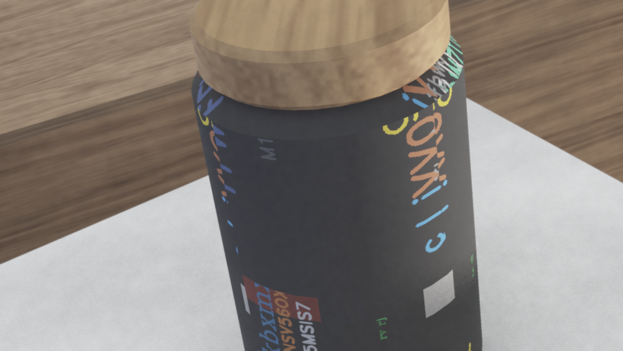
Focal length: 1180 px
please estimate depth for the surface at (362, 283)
28.8 cm
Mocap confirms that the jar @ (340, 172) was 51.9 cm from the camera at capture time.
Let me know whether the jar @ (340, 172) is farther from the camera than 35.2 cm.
yes
